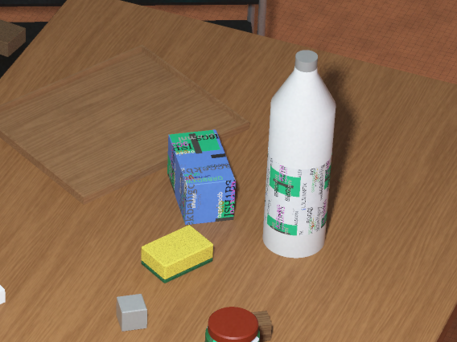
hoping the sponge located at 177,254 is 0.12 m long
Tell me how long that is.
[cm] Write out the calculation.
Depth ≈ 345.9 cm
Endpoints: (146, 268), (207, 240)
Span in pixels = √((207 − 146)² + (268 − 240)²) = 67 px
Focal length ≈ 2500 px
True span = depth × span in pixels ÷ focal length = 345.9 × 67 ÷ 2500 = 9.3 cm
